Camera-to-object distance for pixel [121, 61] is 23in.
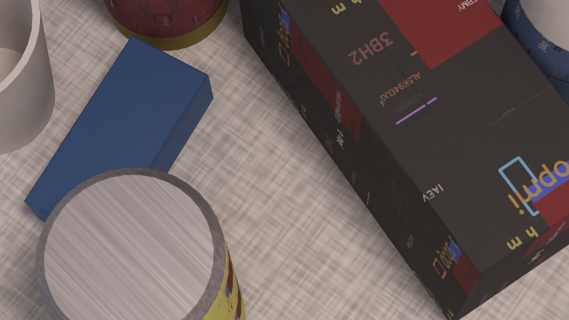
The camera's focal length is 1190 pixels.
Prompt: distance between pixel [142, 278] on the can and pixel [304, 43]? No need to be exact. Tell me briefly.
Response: 5in

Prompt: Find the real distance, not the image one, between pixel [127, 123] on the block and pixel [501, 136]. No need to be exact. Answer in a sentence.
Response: It comes to 7in.

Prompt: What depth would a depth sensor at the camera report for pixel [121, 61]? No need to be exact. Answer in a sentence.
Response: That's 23in.

